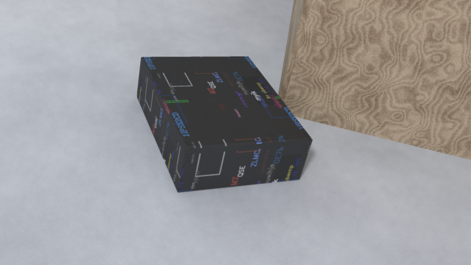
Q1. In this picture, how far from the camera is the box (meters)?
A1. roughly 0.29 m

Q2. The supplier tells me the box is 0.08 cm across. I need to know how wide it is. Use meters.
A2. That 0.08 cm doesn't fit this picture. I'd estimate 0.08 m.

